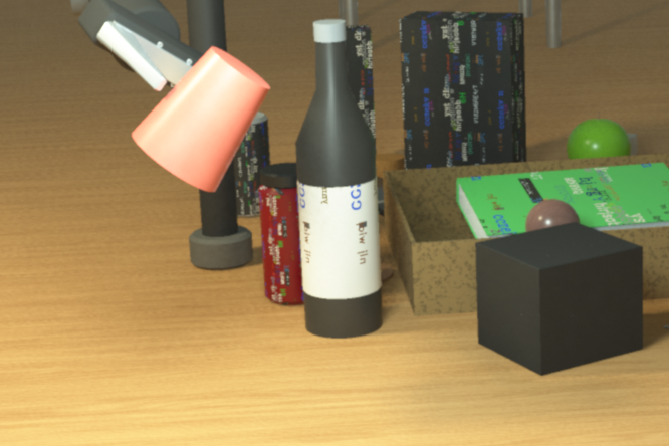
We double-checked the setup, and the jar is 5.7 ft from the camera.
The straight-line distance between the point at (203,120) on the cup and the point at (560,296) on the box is 1.2 ft.
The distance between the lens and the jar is 5.7 ft.
